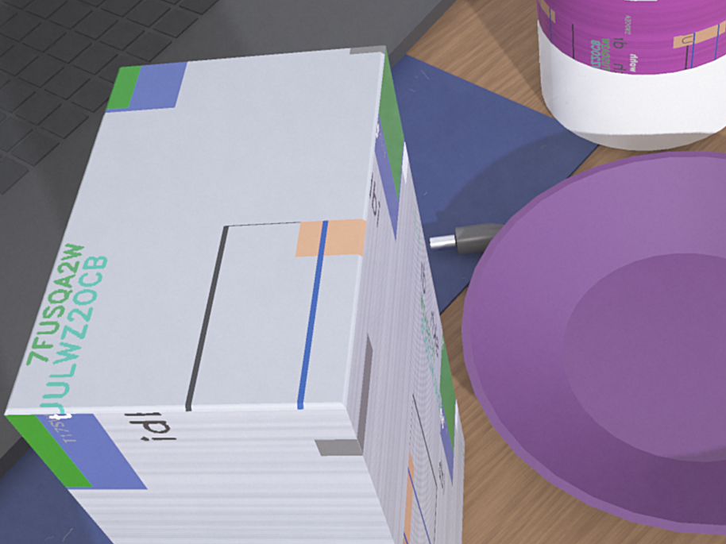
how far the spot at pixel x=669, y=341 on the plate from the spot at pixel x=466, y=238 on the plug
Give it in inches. They're about 3.3 in apart.
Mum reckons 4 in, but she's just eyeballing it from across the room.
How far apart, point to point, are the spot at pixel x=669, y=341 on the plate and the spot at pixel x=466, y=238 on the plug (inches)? Around 3.3 in.
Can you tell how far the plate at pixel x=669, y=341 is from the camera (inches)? About 14.5 in.
